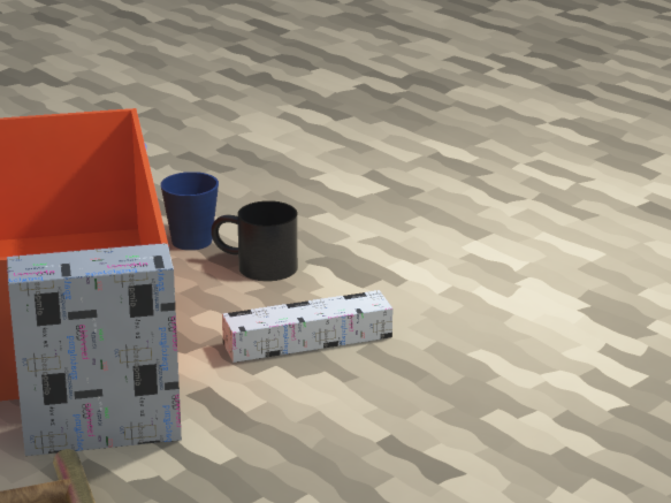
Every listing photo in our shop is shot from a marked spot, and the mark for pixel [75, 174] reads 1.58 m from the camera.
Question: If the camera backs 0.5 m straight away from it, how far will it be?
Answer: 2.08 m

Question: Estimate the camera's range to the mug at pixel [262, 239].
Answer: 1.51 m

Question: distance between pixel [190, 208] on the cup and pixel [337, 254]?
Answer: 0.15 m

